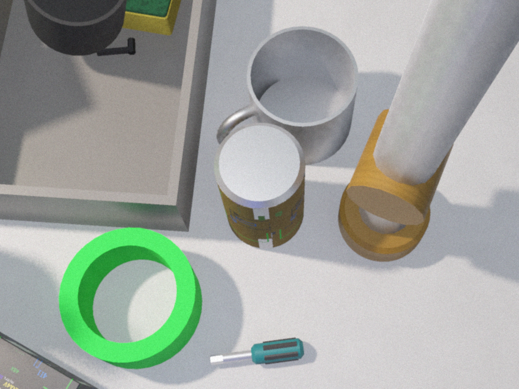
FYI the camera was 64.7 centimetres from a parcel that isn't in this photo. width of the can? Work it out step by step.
Distance from the camera ≈ 55.1 cm
Edges: (218, 185), (304, 185)
Span in pixels = 304 − 218 = 86 px
Focal length ≈ 770 px
True span = distance from the camera × span in pixels ÷ focal length = 55.1 × 86 ÷ 770 = 6.2 cm
